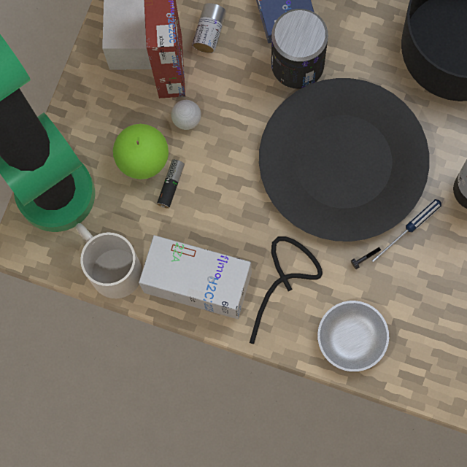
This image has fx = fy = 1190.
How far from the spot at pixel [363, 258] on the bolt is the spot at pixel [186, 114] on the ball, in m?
0.31 metres
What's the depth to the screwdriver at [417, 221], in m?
1.6 metres
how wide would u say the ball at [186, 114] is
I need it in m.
0.04 metres
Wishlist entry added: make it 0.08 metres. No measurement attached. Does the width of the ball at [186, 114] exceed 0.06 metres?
no
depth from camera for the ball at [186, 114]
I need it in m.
1.6 metres
